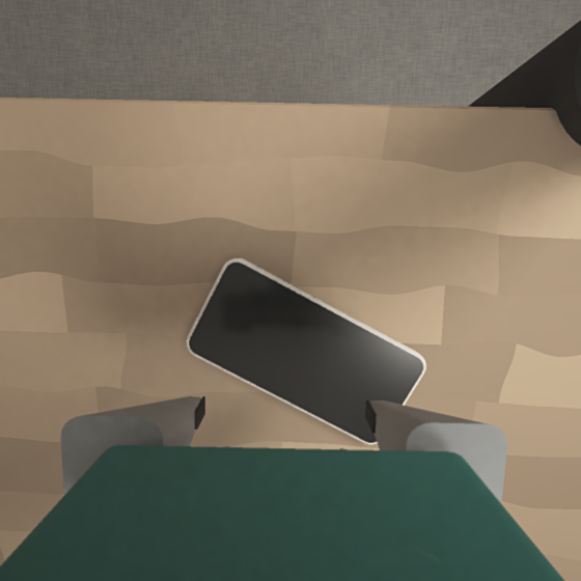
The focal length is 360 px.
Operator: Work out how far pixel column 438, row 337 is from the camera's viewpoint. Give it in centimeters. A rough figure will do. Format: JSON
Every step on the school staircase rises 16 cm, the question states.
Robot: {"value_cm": 23}
